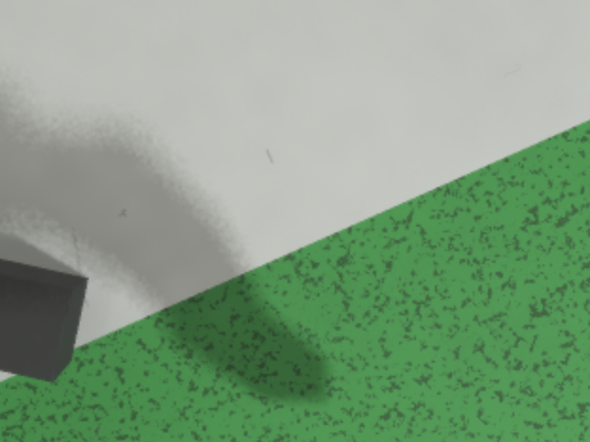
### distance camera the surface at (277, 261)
About 16.5 cm.

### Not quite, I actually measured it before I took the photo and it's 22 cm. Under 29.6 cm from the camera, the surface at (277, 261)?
Yes.

